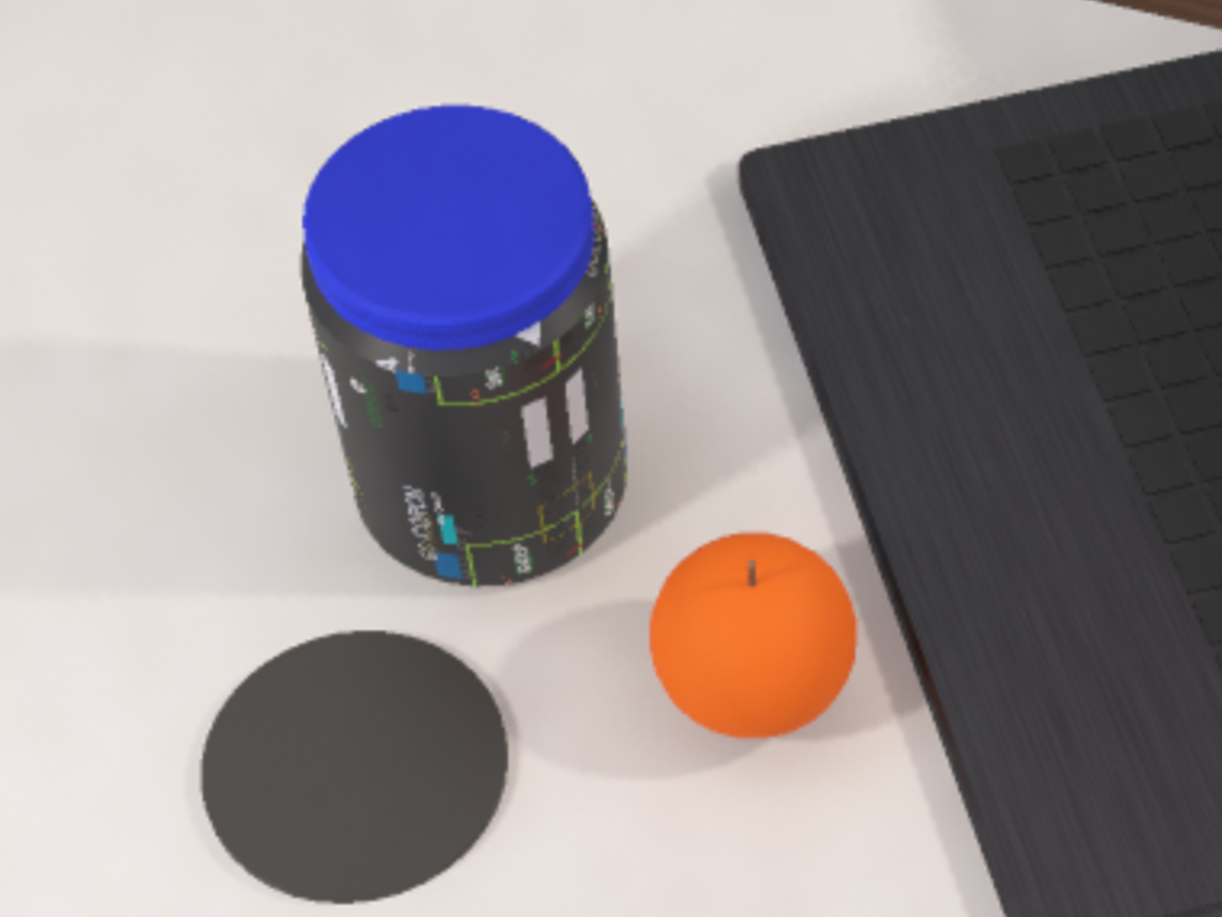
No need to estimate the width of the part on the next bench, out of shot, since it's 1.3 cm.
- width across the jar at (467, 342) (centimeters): 8.2
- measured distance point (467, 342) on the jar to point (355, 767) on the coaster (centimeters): 14.1
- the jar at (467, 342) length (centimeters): 14.8
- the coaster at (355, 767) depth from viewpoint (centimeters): 77.1
